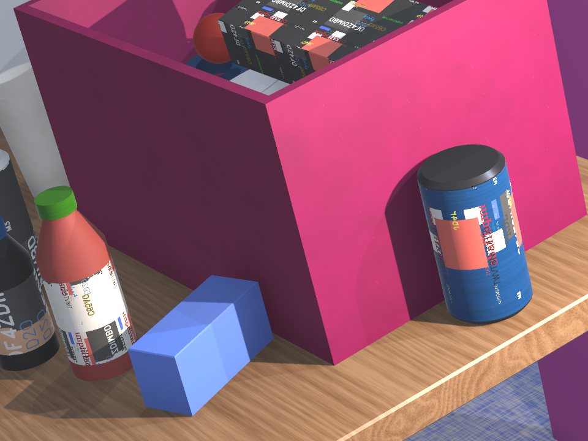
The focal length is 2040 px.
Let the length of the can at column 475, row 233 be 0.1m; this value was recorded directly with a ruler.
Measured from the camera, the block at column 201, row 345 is 1.13m away.
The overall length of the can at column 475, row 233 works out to 0.1m.
